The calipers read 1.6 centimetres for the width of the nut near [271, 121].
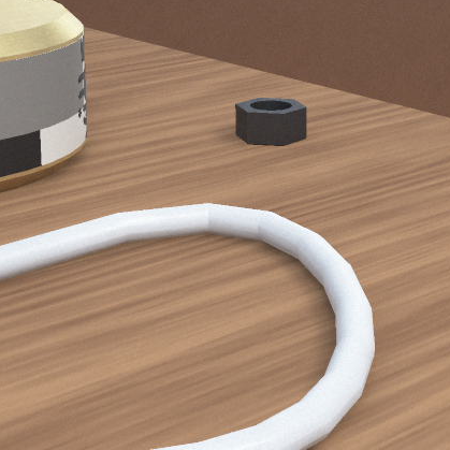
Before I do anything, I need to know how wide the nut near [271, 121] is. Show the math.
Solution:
True span ≈ 1.6 cm (given)
So the width is 1.6 cm.
